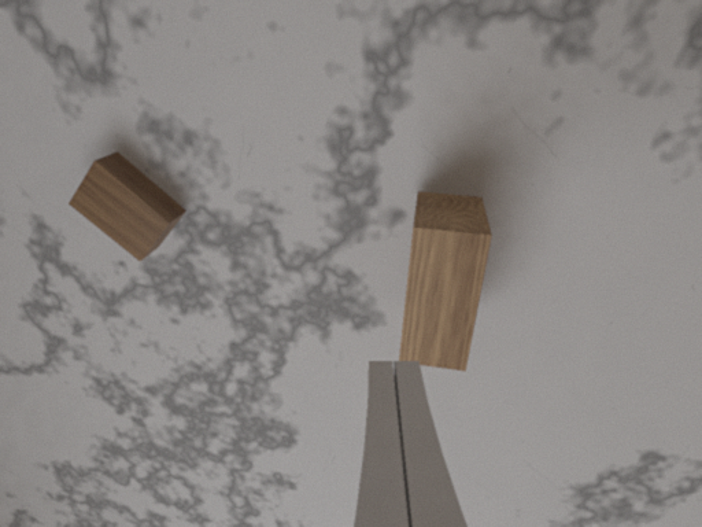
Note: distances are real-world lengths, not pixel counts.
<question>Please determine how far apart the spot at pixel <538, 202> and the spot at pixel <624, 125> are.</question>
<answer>They're about 4.9 cm apart.</answer>
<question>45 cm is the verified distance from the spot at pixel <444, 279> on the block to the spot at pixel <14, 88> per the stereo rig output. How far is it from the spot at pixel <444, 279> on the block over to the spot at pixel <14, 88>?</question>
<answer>It's 45 cm, as stated.</answer>
